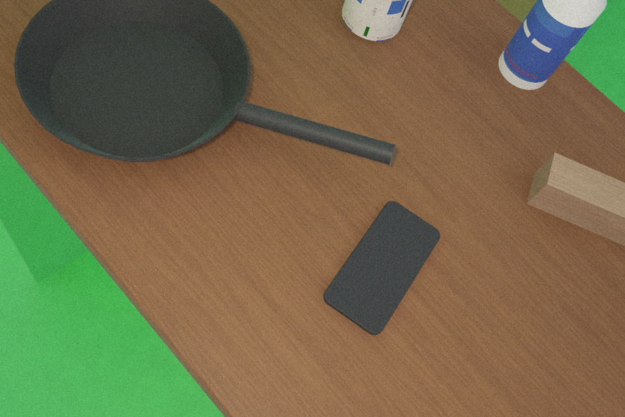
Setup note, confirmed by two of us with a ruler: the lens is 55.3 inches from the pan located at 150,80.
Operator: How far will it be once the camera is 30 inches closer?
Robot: 25.3 inches.
